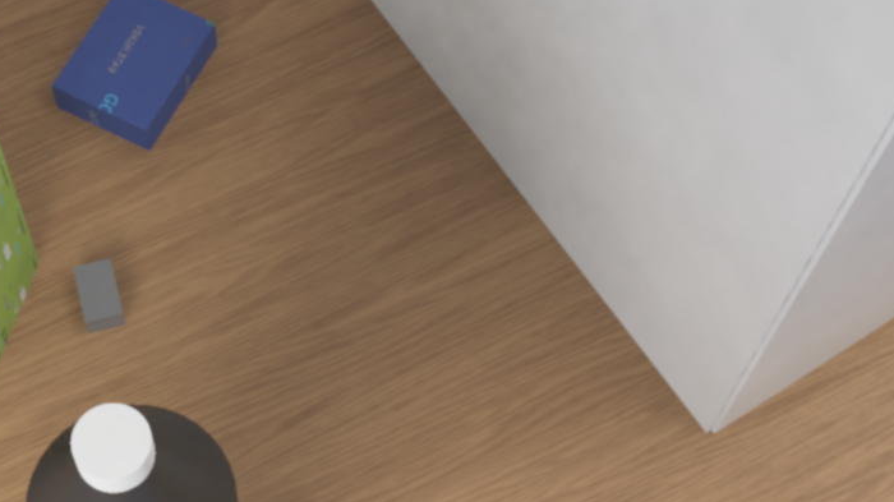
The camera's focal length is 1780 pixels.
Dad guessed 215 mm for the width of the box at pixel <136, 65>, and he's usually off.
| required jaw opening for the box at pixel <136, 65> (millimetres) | 70 |
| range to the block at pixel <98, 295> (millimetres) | 1013 |
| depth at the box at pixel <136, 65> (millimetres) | 1064 |
